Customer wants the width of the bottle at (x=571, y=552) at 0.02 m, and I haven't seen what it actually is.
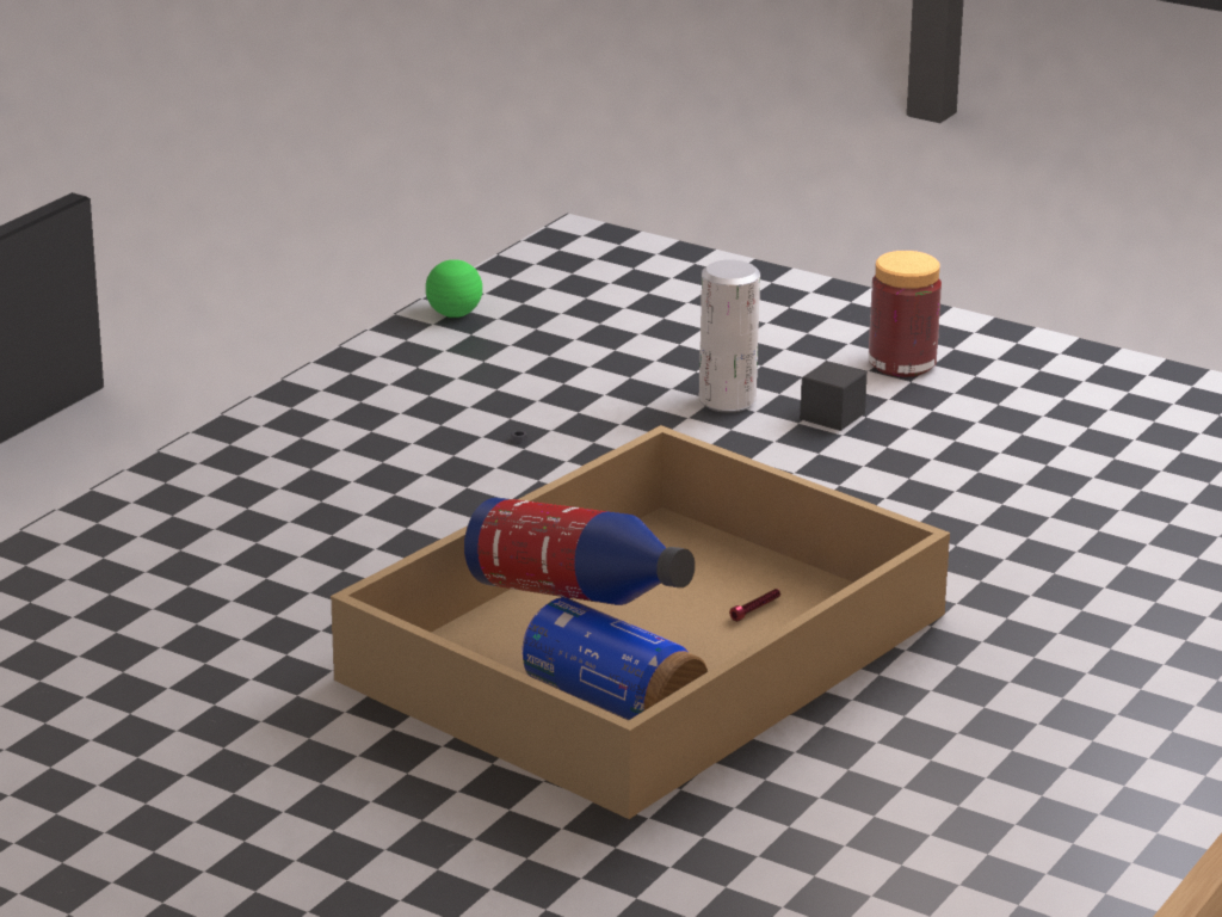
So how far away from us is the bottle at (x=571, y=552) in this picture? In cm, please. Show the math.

Actual span ≈ 6.8 cm
Endpoints: (573, 597), (586, 509)
Span in the image = √((586 - 573)² + (597 - 509)²) = 89 px
Focal length ≈ 3070 px
Distance = focal length × actual span / span in the image = 3070 × 6.8 / 89 = 234.6 cm
